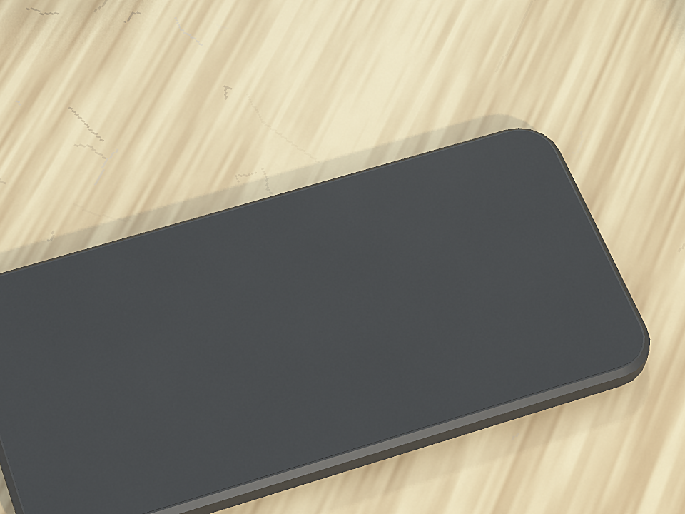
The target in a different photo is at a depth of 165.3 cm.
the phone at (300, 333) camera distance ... 58.4 cm
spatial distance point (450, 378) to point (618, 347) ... 4.3 cm
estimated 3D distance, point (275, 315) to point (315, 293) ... 1.2 cm
